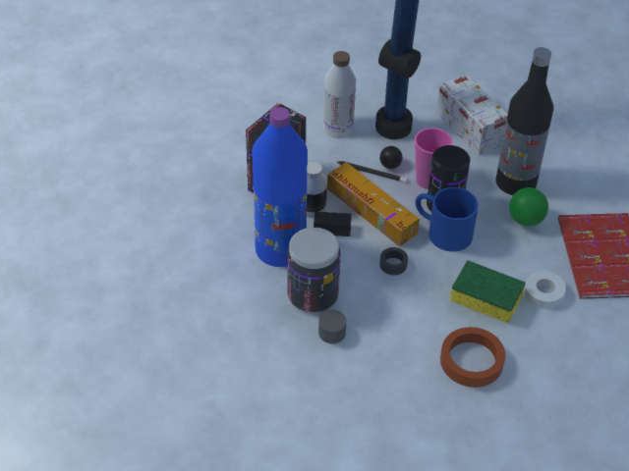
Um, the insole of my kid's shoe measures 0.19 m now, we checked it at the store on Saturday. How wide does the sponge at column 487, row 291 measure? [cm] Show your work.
Distance ≈ 193.2 cm
Endpoints: (479, 311), (495, 270)
Apparent size = √((495 - 479)² + (311 - 270)²) = 44 px
Focal length ≈ 1160 px
True size = distance × apparent size / focal length = 193.2 × 44 / 1160 = 7.3 cm
